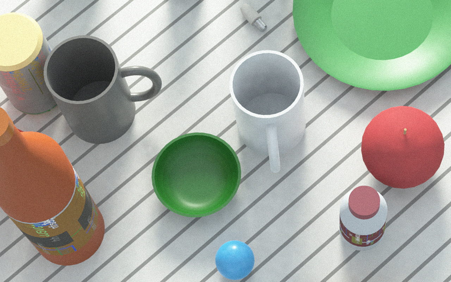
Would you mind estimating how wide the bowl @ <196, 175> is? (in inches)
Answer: about 3.6 inches
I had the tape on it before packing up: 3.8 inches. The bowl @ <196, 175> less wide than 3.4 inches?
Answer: no
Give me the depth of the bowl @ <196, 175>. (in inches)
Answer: about 50.2 inches
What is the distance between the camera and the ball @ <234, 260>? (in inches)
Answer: about 47.1 inches
